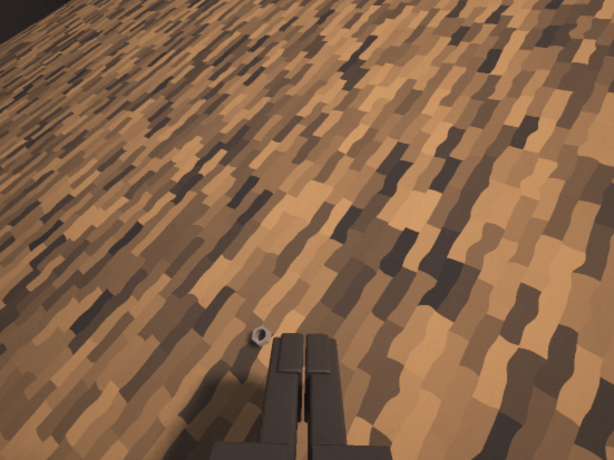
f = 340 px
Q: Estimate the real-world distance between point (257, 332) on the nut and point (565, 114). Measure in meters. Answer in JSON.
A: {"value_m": 0.257}
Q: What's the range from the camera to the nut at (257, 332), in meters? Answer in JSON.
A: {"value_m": 0.202}
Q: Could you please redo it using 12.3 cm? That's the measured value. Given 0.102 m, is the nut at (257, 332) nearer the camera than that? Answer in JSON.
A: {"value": false}
